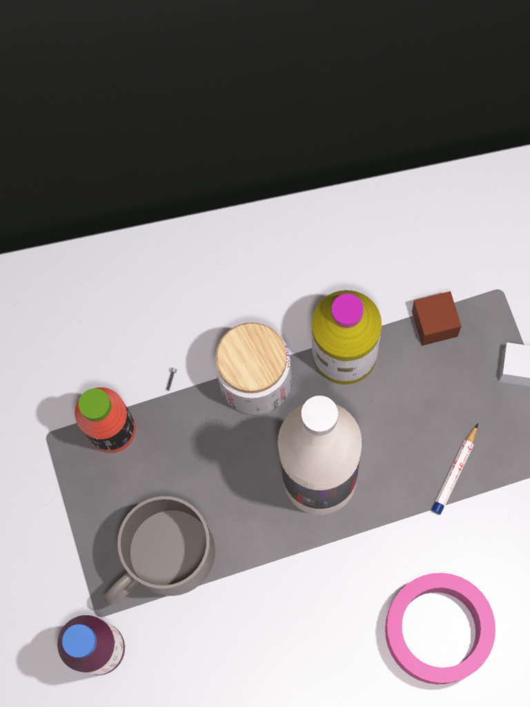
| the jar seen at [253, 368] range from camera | 1349 millimetres. |
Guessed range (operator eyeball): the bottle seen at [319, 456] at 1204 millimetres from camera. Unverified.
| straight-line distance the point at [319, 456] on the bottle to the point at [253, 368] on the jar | 179 millimetres. |
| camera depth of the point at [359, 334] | 1324 millimetres. |
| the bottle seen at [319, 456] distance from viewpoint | 1197 millimetres. |
